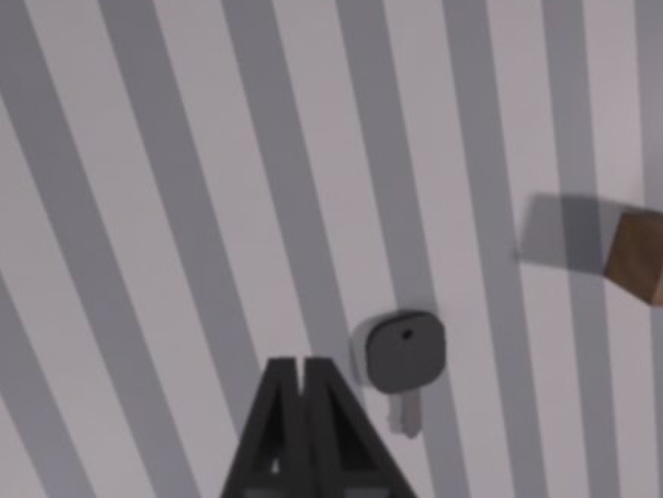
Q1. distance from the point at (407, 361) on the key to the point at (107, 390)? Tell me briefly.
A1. Somewhere around 9.6 cm.

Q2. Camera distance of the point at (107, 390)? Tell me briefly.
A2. Roughly 23.9 cm from the viewpoint.

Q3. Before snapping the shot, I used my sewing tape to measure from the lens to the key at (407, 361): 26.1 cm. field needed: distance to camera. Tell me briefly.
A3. 26.1 cm, going by the figure you gave.

